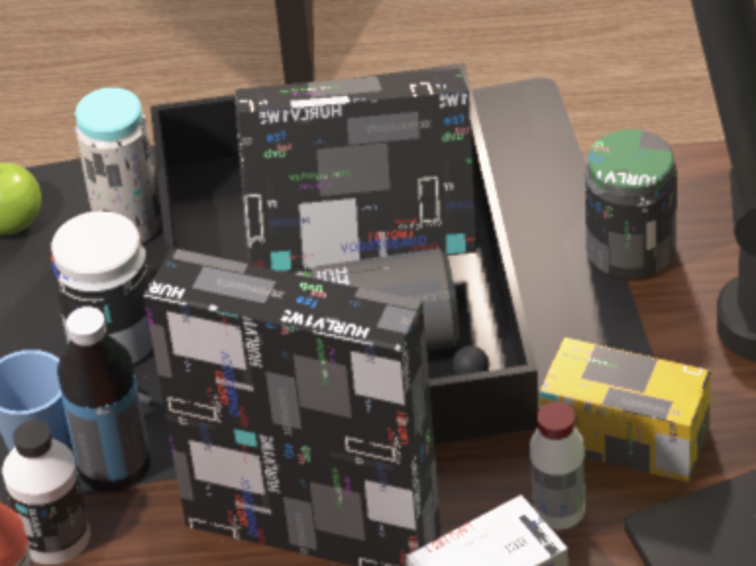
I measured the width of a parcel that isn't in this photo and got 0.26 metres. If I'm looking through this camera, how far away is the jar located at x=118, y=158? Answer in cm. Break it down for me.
Real size ≈ 6.2 cm
Edges: (85, 171), (152, 160)
Size in the image = √((152 − 85)² + (171 − 160)²) = 68 px
Focal length ≈ 2790 px
Depth = focal length × real size ÷ size in the image = 2790 × 6.2 ÷ 68 = 254.4 cm
